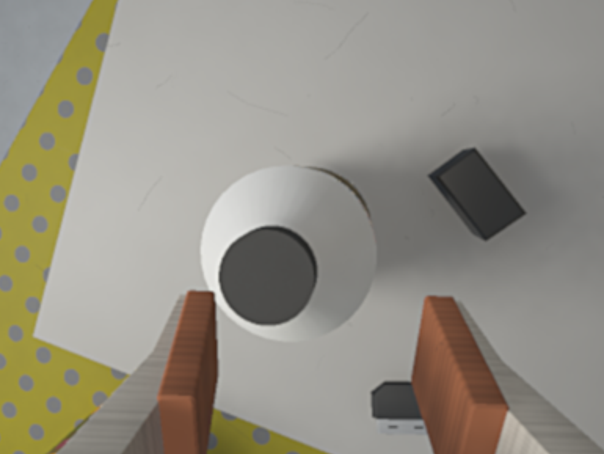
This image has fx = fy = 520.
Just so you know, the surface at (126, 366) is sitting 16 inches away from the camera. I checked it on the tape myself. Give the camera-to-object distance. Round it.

16 inches

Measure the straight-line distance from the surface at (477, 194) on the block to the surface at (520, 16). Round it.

5 inches

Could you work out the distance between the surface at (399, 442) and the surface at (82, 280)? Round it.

11 inches

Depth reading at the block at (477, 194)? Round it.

13 inches

